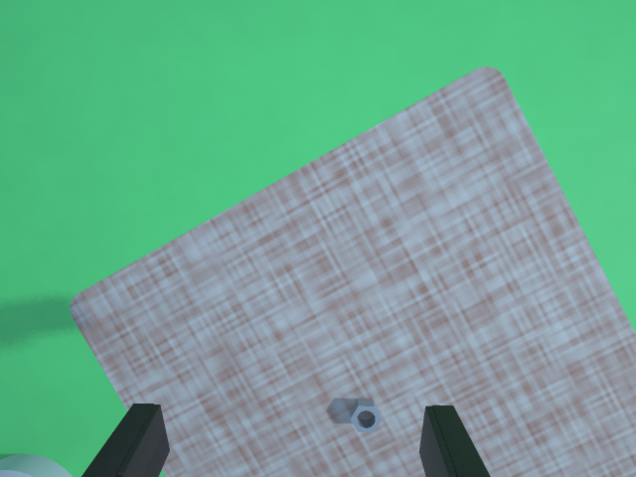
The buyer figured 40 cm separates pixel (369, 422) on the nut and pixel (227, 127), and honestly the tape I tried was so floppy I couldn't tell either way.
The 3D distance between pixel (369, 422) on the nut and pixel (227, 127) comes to 23.3 cm.
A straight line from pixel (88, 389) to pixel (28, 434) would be 6.3 cm long.
